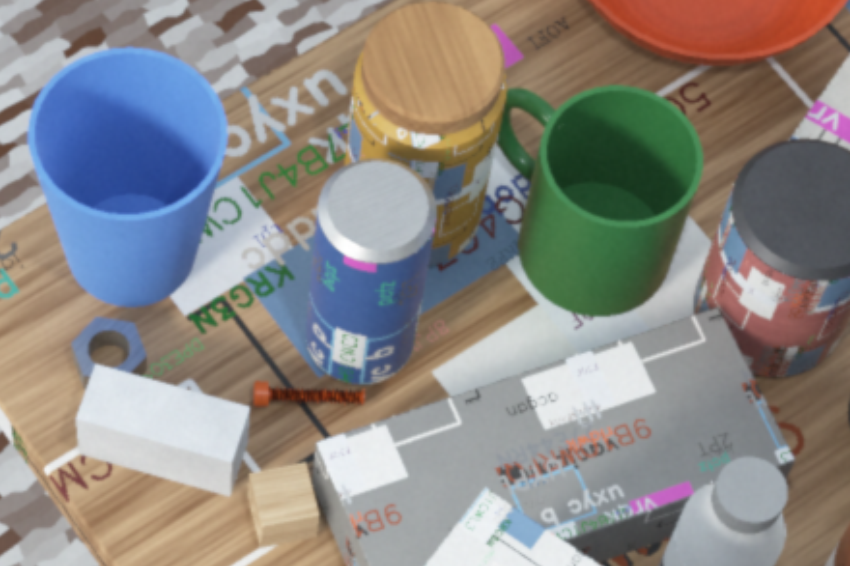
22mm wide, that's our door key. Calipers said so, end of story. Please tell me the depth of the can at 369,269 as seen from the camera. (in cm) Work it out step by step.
Real size ≈ 5.1 cm
Edge pixels: (313, 265), (425, 277)
Size in pixels = √((425 - 313)² + (277 - 265)²) = 113 px
Focal length ≈ 2740 px
Depth = focal length × real size / size in pixels = 2740 × 5.1 / 113 = 123.7 cm
